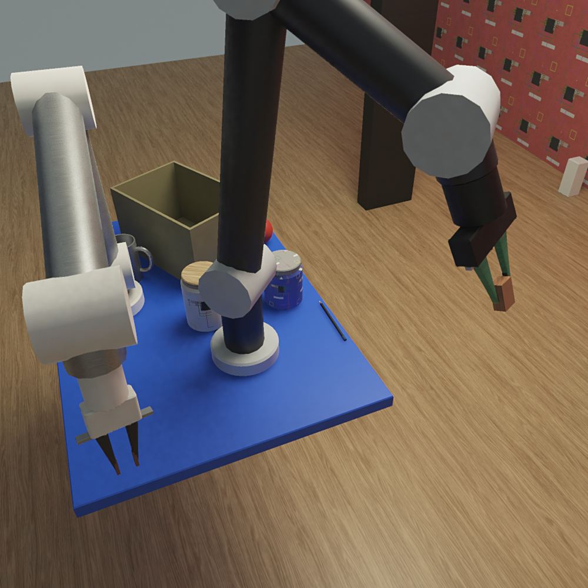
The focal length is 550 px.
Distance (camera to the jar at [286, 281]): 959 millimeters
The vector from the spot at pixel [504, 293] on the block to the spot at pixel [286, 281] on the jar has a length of 404 millimeters.
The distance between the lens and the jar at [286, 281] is 959 millimeters.
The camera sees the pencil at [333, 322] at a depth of 968 millimeters.
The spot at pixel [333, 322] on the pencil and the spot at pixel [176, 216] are 496 millimeters apart.
